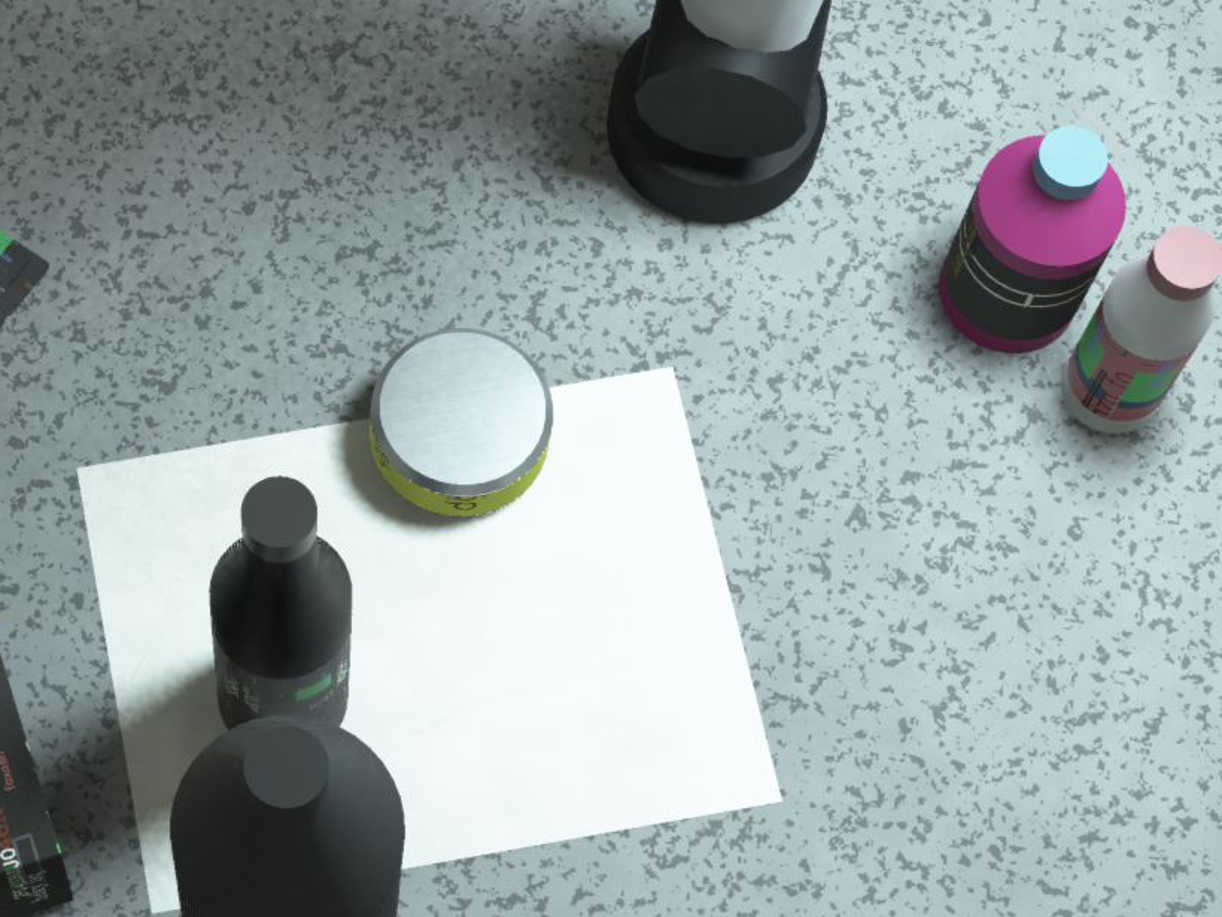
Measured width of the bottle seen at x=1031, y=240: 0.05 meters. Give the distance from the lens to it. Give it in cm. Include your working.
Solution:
True size ≈ 5.0 cm (your figure)
Edges: (969, 206), (1099, 271)
Size in pixels = √((1099 - 969)² + (271 - 206)²) = 145 px
Focal length ≈ 3100 px
Distance = focal length × true size / size in pixels = 3100 × 5.0 / 145 = 106.9 cm
